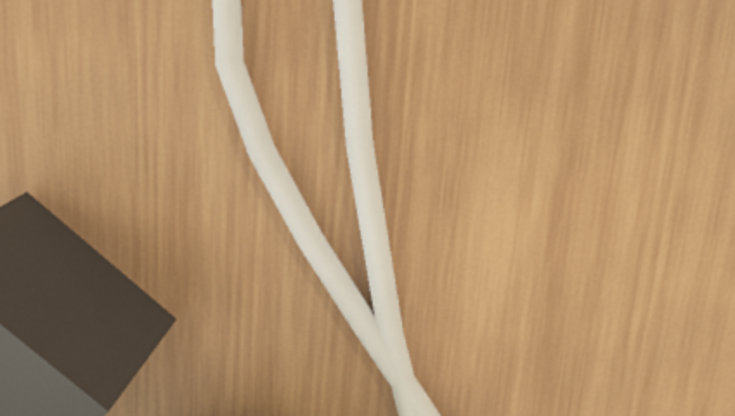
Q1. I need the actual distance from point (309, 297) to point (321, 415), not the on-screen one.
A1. Somewhere around 3.3cm.

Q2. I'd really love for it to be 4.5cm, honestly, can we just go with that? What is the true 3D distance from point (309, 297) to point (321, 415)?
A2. Around 3.3cm.

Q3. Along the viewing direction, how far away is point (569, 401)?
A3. Point (569, 401) sits about 22.1cm away.

